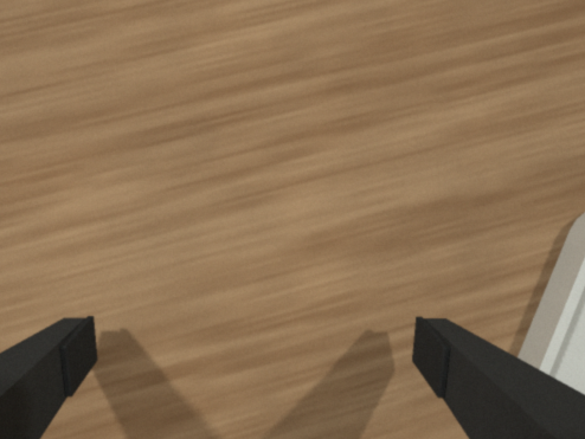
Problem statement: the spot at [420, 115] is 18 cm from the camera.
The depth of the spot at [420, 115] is 18 cm.
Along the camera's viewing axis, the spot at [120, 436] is 14.8 cm out.
